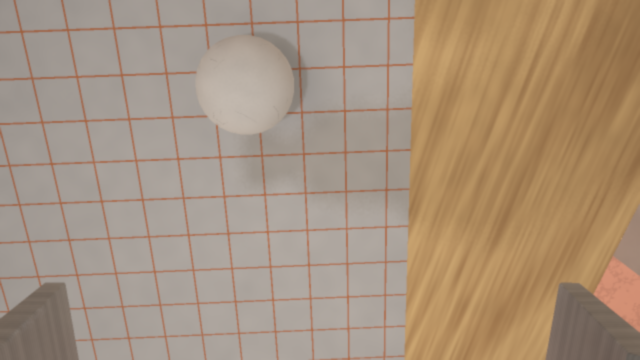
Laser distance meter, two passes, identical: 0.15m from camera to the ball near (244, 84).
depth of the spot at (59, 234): 0.2m
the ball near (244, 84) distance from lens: 0.15m
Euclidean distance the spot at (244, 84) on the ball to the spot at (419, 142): 0.08m
